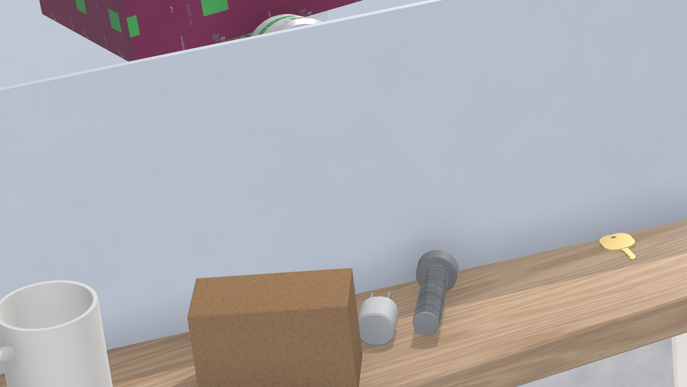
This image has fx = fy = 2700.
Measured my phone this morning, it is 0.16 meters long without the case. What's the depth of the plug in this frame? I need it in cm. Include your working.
True span: about 2.9 cm
Edge pixels: (358, 319), (397, 318)
Apparent span = sqrt((397 - 358)^2 + (319 - 318)^2) = 39 px
Depth = focal length * true span / apparent span = 2700 * 2.9 / 39 = 200.8 cm
